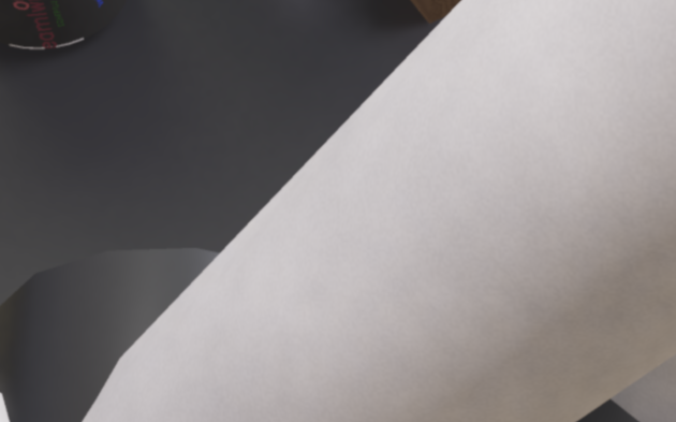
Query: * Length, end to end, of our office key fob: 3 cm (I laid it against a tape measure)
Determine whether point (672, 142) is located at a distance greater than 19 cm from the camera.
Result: Yes.
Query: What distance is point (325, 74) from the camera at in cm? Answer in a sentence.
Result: The z-distance from the camera to point (325, 74) is 60 cm.
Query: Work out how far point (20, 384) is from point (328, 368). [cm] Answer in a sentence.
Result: The direct distance between point (20, 384) and point (328, 368) works out to 12 cm.
